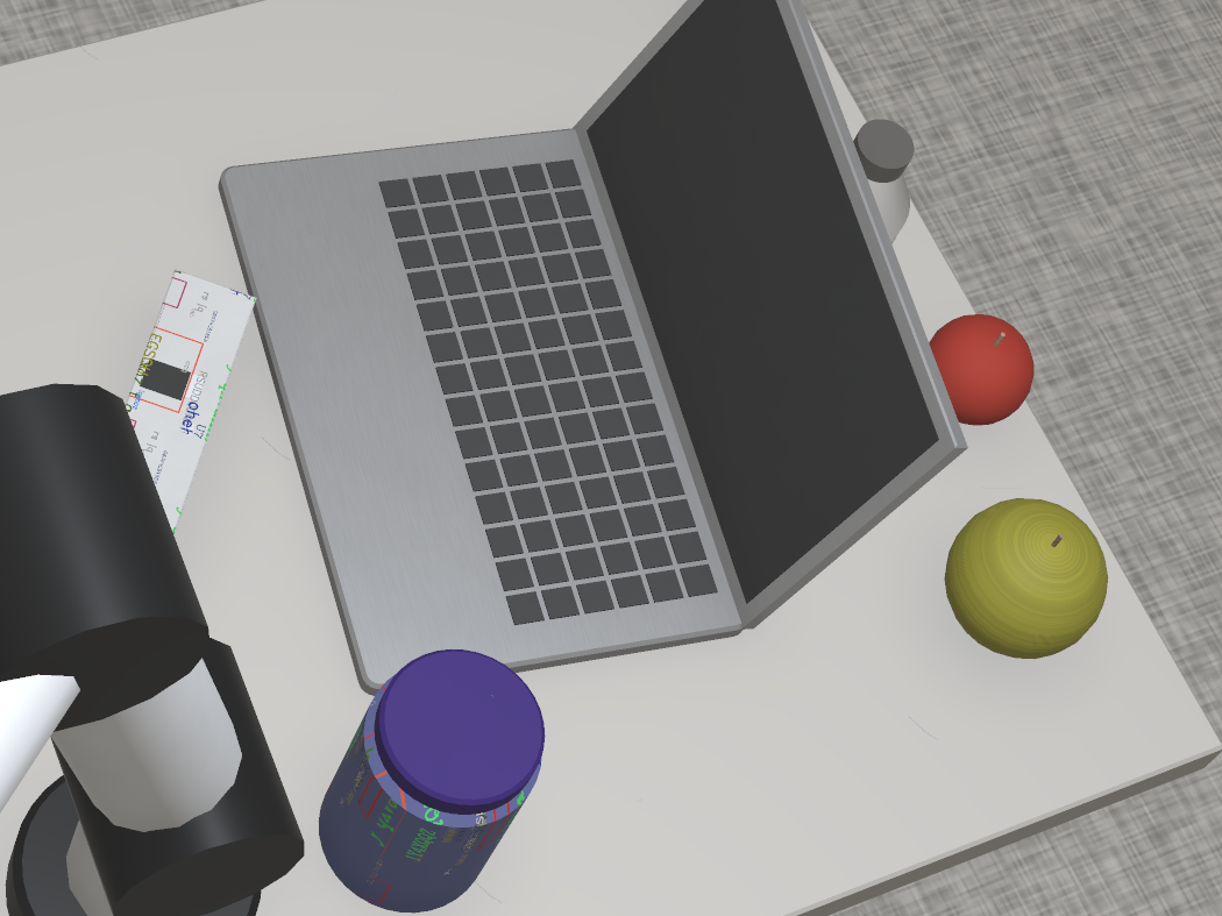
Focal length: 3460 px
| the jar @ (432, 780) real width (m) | 0.08 |
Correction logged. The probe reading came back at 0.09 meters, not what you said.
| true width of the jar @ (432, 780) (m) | 0.09 |
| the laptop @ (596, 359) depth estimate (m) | 2.03 |
